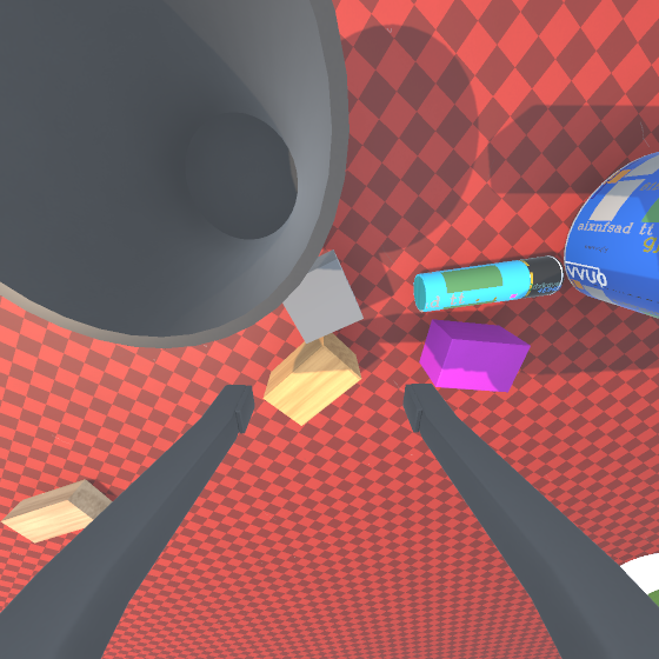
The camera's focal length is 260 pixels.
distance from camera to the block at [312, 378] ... 14.2 cm.
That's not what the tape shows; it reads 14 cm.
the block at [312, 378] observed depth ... 14 cm.
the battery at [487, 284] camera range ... 13 cm.
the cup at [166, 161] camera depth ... 10.7 cm.
